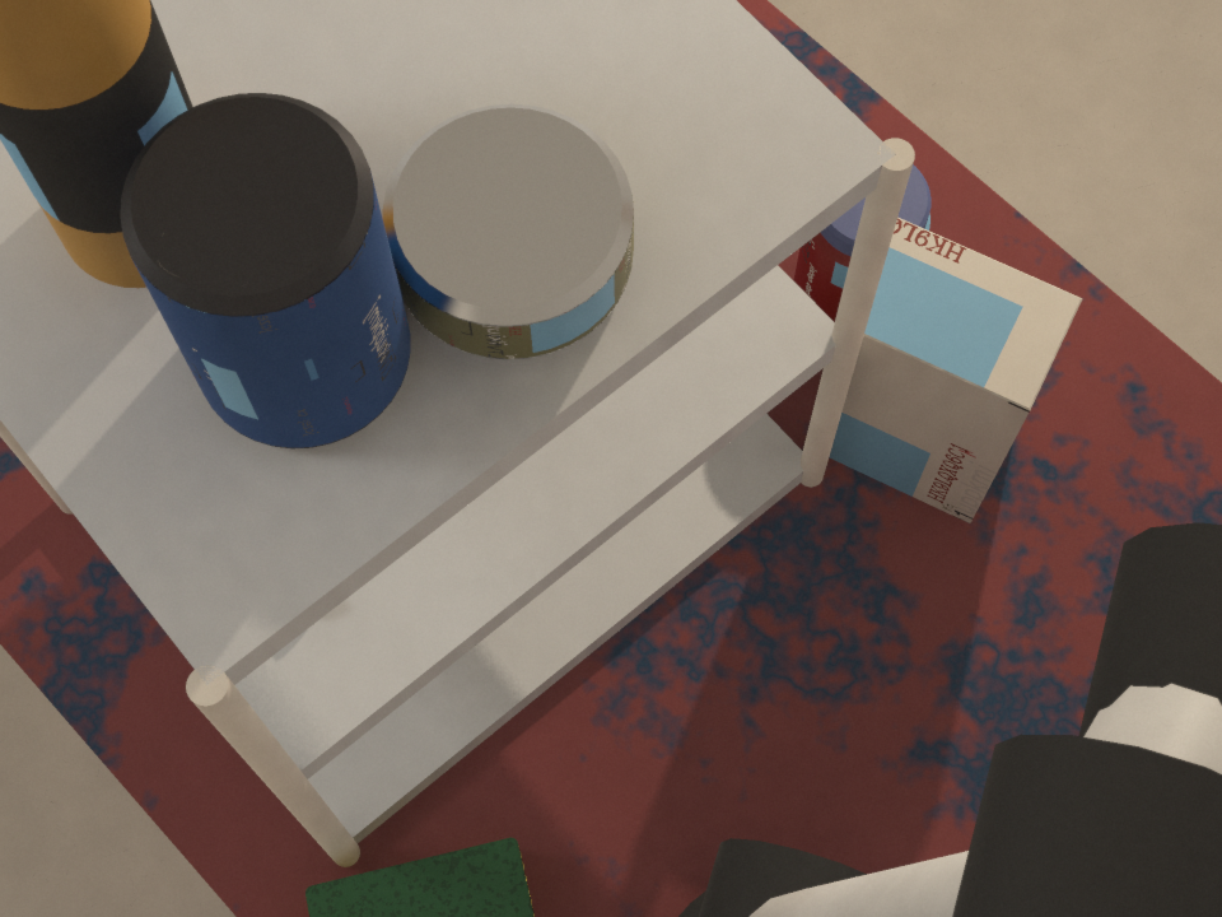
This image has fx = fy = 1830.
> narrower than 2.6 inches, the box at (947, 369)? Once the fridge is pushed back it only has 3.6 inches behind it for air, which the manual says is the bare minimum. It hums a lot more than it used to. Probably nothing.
no
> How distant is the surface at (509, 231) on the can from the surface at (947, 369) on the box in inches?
Roughly 11 inches.
